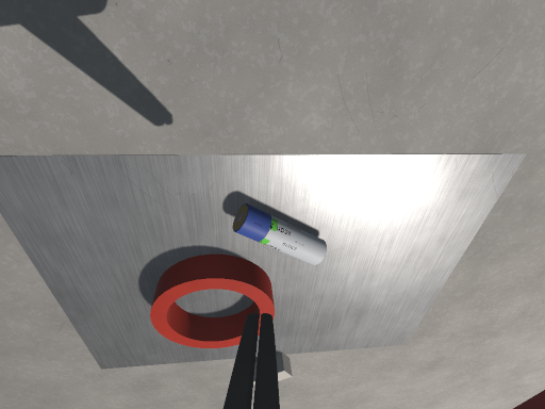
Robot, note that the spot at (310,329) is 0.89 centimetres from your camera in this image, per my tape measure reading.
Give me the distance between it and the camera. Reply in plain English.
Roughly 32 centimetres. The 0.89 centimetres figure must have the wrong number or unit.

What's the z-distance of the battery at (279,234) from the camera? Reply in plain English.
About 20.3 centimetres.

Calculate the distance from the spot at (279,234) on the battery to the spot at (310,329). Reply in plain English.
I get 16.7 centimetres.

